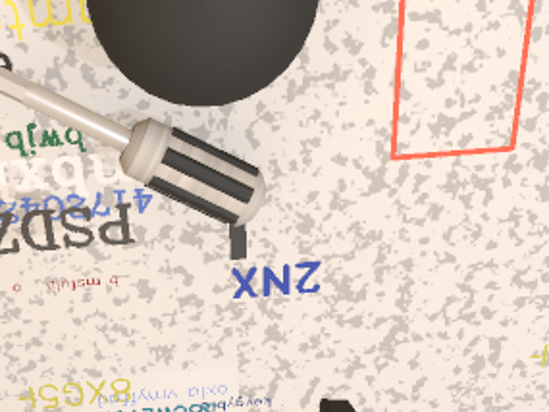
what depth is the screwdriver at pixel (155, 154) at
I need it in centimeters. 21.4 cm
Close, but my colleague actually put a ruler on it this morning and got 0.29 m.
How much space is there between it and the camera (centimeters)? 29 cm
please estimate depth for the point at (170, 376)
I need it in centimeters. 35.4 cm
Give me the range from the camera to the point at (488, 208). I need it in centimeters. 34.7 cm
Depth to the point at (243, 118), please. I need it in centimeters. 31.6 cm
